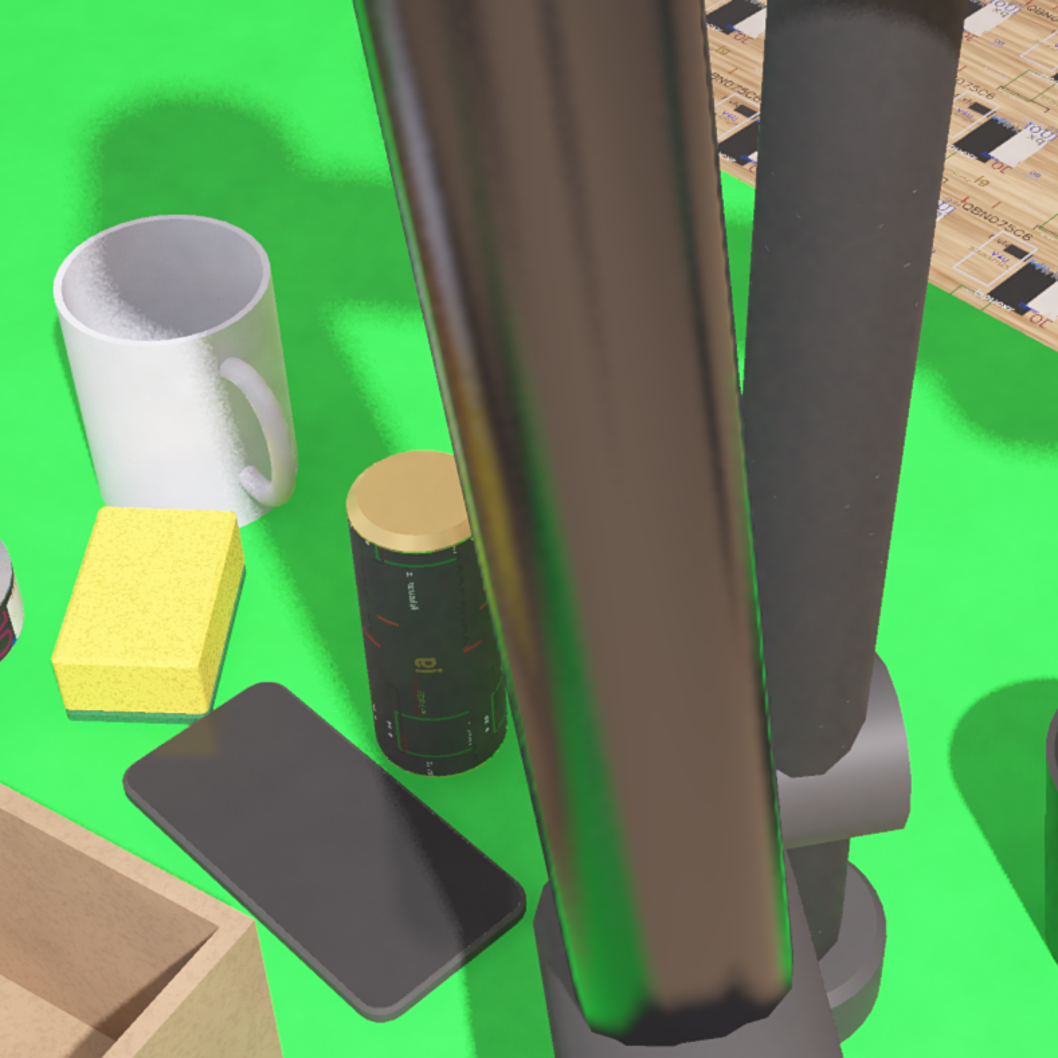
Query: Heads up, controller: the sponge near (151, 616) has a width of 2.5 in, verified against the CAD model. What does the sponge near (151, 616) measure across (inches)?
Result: Width-wise, the sponge near (151, 616) comes in at 2.5 in.
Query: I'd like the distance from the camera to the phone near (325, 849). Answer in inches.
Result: Seen from the camera, the phone near (325, 849) lies at a depth of 32.3 in.
